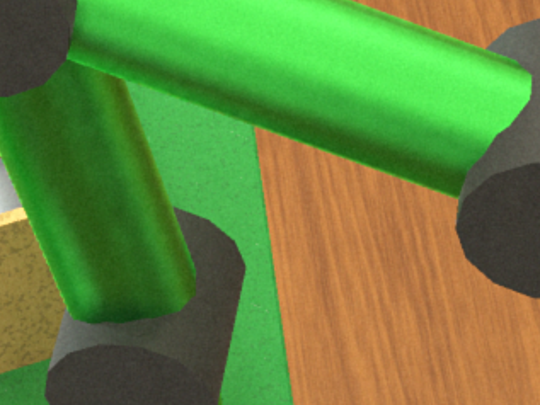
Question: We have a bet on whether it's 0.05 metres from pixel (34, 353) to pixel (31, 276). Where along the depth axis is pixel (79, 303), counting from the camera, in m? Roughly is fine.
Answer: 1.12

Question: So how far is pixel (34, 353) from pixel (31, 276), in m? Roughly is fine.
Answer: 0.06

